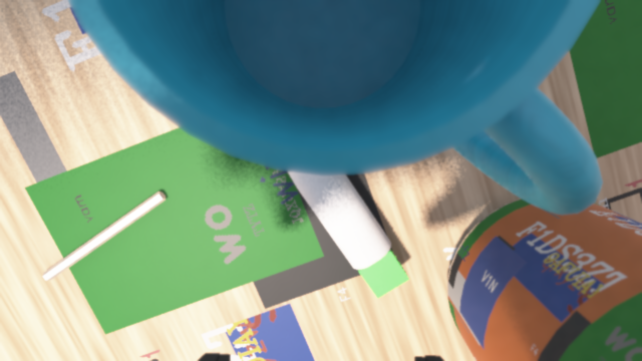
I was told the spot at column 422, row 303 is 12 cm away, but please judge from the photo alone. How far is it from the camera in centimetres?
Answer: Roughly 15.8 cm from the viewpoint.
